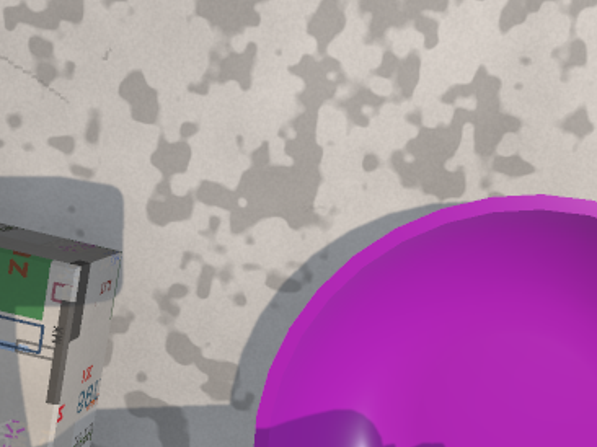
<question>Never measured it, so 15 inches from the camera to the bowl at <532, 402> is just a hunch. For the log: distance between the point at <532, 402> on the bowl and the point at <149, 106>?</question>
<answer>4 inches.</answer>
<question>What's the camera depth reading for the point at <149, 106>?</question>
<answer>7 inches.</answer>
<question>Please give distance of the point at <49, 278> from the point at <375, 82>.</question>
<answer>3 inches.</answer>
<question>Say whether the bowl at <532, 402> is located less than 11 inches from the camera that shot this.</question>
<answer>Yes.</answer>
